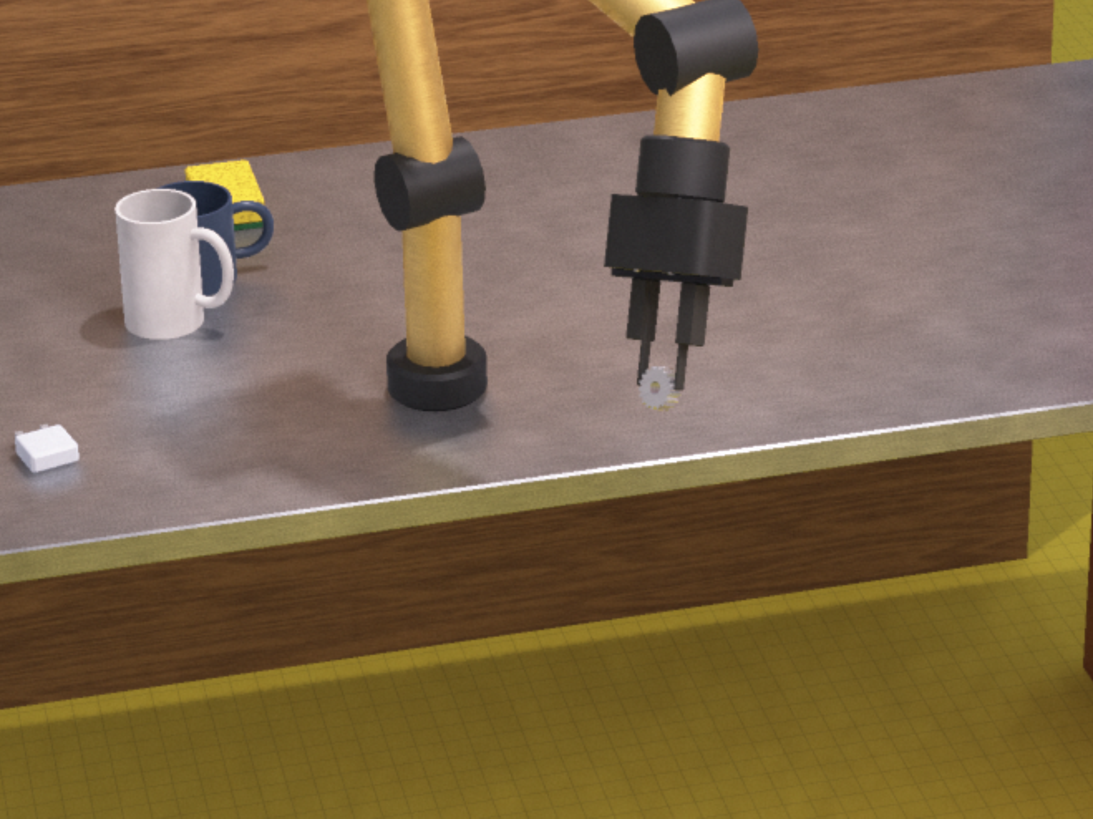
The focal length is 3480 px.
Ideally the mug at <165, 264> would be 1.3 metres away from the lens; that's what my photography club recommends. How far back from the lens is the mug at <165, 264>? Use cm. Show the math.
True size ≈ 9.7 cm
Opposite edges: (120, 267), (230, 258)
Size in the image = √((230 − 120)² + (267 − 258)²) = 110 px
Depth = focal length × true size ÷ size in the image = 3480 × 9.7 ÷ 110 = 306.9 cm
